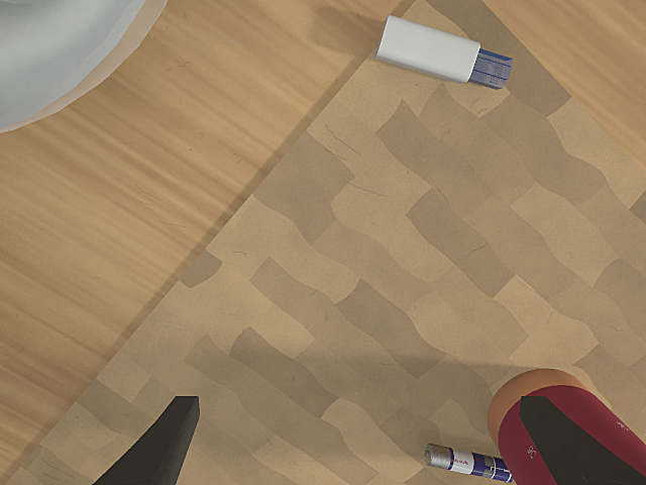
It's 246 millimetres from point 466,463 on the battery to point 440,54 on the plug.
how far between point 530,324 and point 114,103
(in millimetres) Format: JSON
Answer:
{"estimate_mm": 276}
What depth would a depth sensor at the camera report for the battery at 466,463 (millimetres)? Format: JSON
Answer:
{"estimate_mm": 287}
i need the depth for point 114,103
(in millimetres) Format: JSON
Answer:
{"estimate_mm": 247}
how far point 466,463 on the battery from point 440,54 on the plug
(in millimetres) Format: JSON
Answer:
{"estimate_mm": 246}
